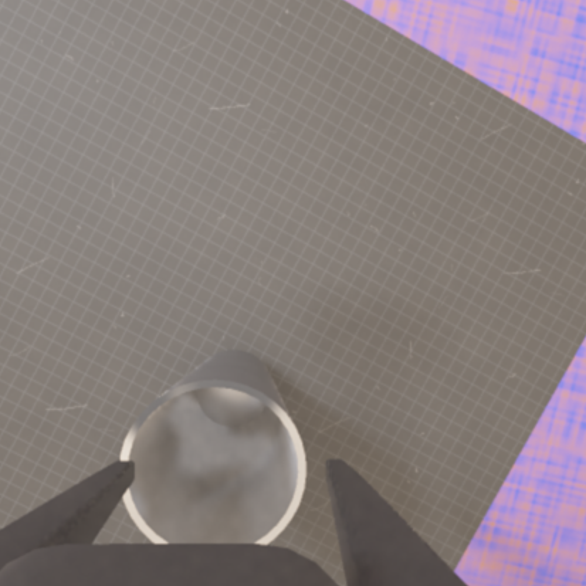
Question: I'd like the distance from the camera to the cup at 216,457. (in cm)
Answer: It's about 22.4 cm away.

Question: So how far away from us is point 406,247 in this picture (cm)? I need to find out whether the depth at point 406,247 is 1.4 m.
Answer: It's 25.9 cm away.

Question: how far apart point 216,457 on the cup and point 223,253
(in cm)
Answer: I'd say 11.7 cm.

